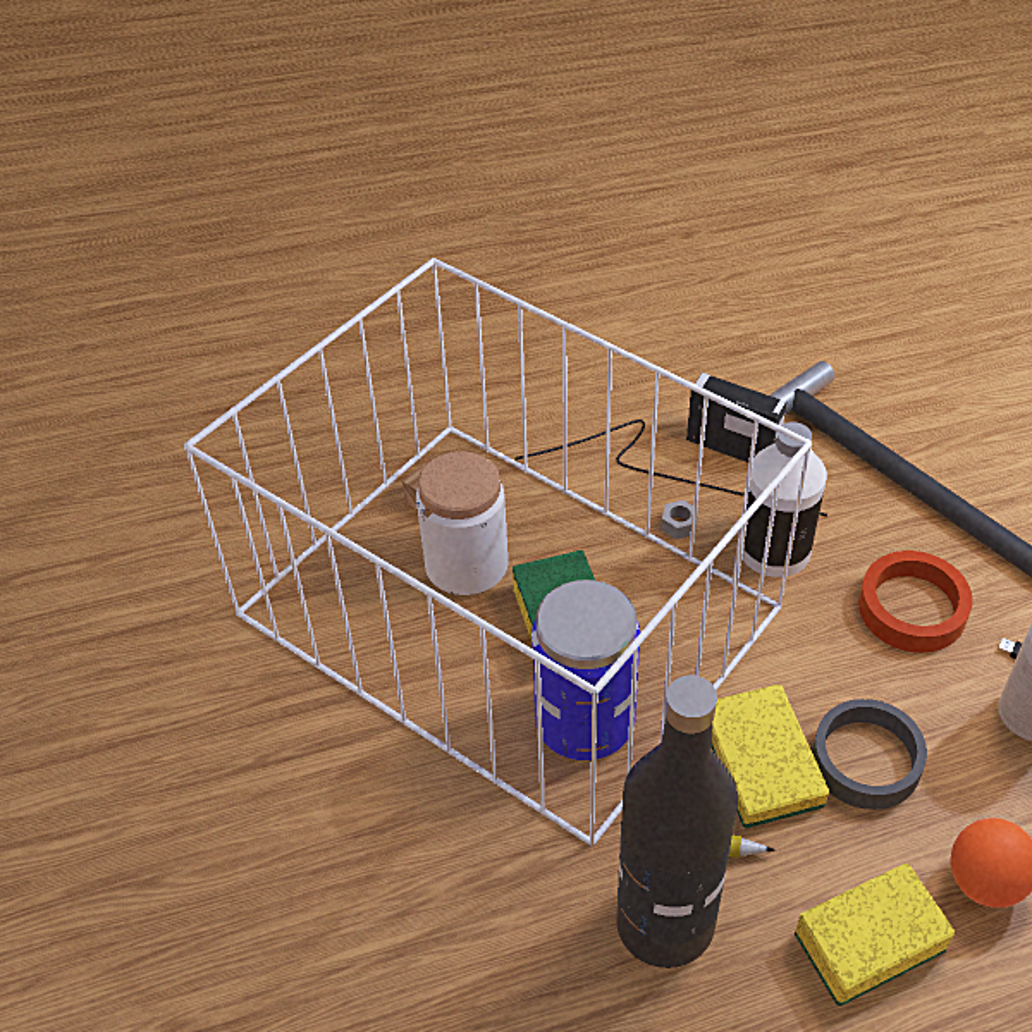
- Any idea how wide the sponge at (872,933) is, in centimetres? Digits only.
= 6.8
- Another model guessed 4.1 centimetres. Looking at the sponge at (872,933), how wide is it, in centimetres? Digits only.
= 6.8
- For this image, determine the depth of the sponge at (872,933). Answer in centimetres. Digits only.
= 97.4
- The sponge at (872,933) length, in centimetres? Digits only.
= 10.4
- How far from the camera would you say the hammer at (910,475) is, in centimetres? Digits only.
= 130.3
